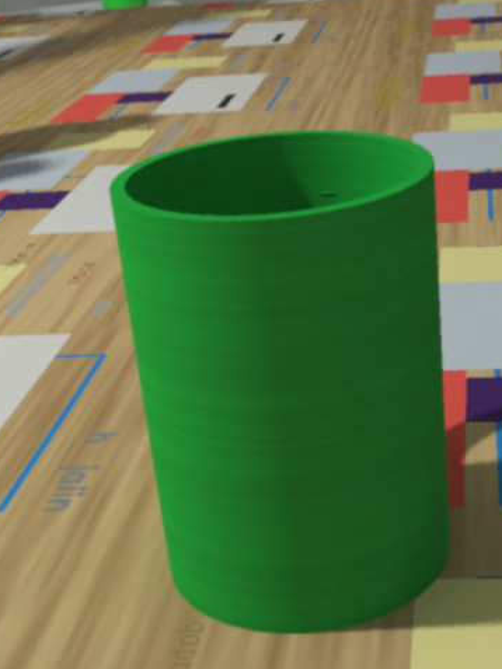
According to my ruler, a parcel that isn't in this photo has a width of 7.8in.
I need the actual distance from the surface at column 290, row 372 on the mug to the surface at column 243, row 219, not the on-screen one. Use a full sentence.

In the real scene, the surface at column 290, row 372 on the mug and the surface at column 243, row 219 are separated by 1.2in, point to point.

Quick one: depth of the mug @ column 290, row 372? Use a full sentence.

The distance between the lens and the mug @ column 290, row 372 is 9in.

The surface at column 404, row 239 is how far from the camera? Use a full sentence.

The camera sees the surface at column 404, row 239 at a depth of 9.1in.

